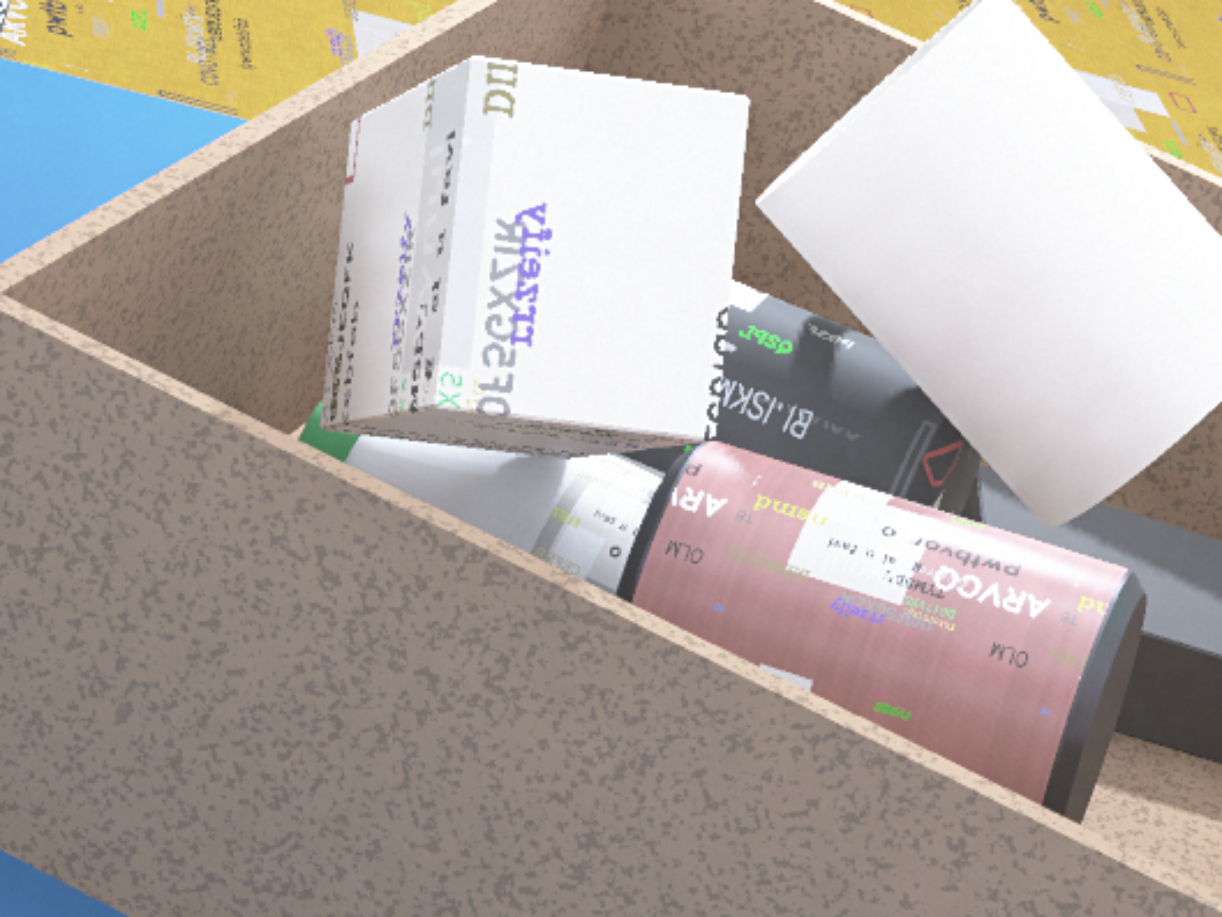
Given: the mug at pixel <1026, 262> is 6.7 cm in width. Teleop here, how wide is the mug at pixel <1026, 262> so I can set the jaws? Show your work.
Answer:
Physical size = 6.7 cm, as given
So the width is 6.7 cm.
